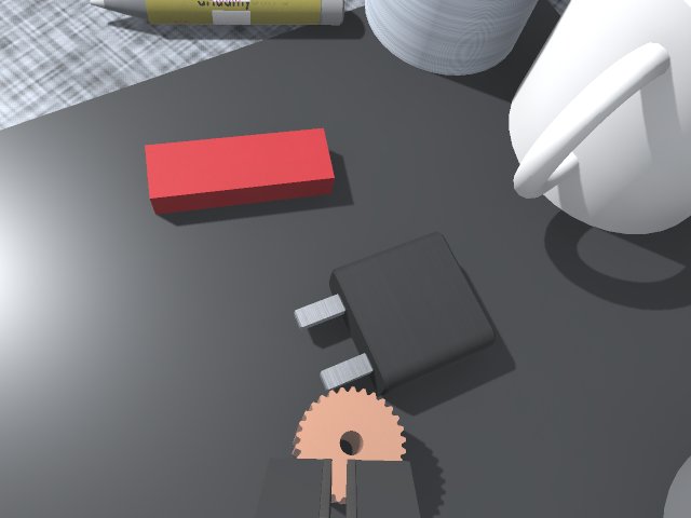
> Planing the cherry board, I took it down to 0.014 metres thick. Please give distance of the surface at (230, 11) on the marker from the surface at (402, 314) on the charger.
~0.144 metres
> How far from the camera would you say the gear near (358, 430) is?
~0.174 metres
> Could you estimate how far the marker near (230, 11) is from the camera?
~0.243 metres
